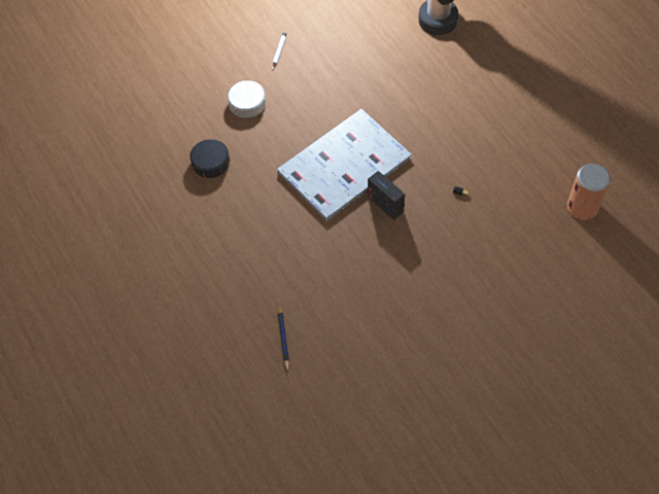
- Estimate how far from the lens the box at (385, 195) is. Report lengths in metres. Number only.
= 1.97
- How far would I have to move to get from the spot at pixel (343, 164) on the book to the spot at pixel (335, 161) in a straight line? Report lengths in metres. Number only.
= 0.02
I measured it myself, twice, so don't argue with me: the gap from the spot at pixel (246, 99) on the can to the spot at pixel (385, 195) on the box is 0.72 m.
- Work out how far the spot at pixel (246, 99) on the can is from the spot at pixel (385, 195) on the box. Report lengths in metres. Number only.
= 0.72
